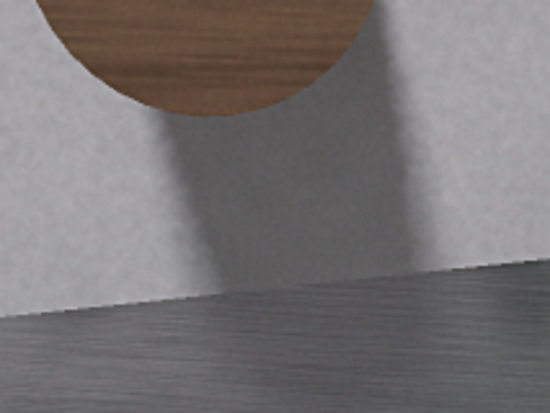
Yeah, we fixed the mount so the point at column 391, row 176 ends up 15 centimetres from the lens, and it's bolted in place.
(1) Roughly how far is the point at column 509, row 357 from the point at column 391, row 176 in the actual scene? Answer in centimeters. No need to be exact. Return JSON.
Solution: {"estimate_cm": 4}
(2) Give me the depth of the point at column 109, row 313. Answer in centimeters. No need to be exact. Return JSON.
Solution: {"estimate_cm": 16}
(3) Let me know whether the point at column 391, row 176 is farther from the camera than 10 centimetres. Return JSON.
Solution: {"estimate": true}
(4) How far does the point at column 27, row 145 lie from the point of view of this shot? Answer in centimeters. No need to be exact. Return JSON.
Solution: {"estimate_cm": 15}
